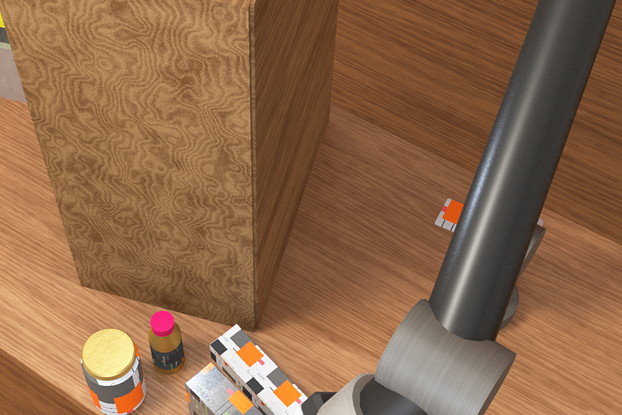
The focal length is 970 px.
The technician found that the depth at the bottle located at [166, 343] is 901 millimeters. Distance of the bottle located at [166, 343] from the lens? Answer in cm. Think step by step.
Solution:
Depth ≈ 90.1 cm (given)
Answer: 90.1 cm
